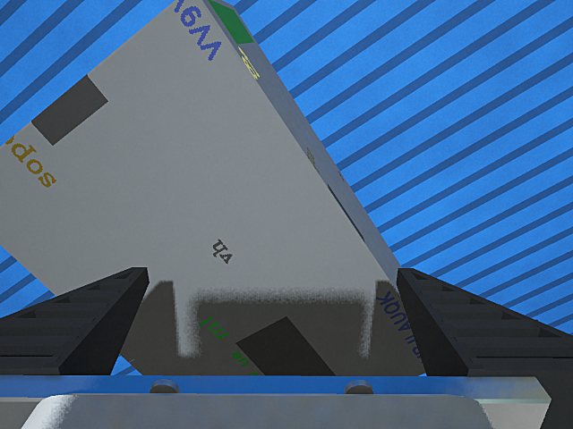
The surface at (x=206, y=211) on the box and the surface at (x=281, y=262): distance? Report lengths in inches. 1.3
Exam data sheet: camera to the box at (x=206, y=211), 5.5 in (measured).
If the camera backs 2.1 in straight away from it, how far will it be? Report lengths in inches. 7.6
